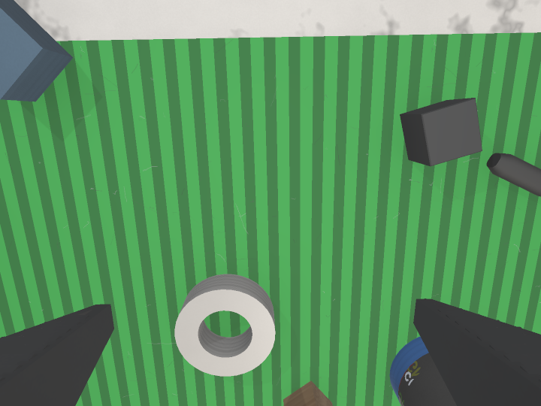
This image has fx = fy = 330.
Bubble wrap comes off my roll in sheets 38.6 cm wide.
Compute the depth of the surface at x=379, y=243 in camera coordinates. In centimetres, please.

20.4 cm

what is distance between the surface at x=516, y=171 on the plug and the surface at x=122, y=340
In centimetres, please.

25.7 cm

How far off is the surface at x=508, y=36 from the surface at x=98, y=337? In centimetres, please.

23.3 cm

